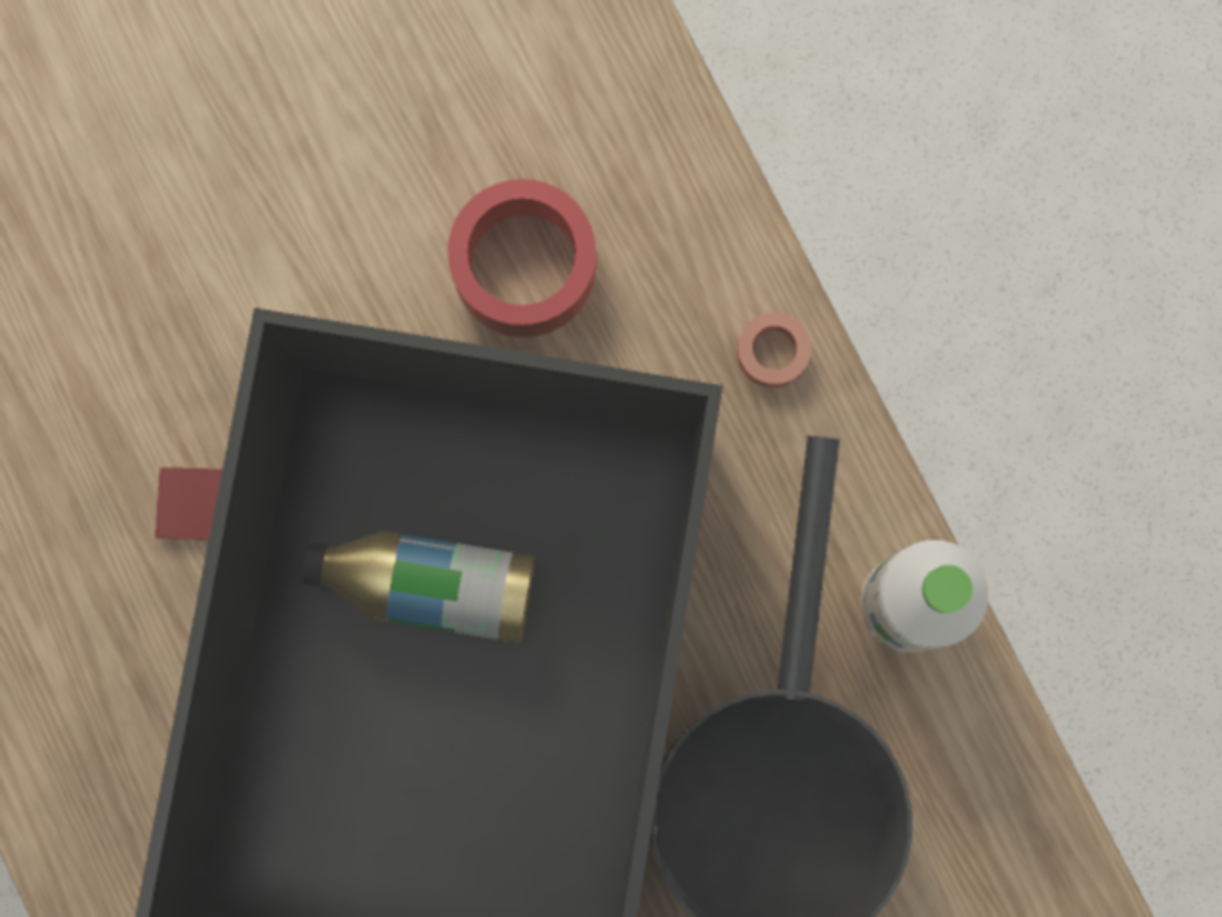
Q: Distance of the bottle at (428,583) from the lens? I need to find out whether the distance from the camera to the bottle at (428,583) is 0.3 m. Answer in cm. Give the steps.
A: Physical size ≈ 15.6 cm
Opposite edges: (304, 561), (528, 600)
Size in pixels = √((528 - 304)² + (600 - 561)²) = 227 px
Focal length ≈ 2000 px
Depth = focal length × physical size / size in pixels = 2000 × 15.6 / 227 = 137.4 cm
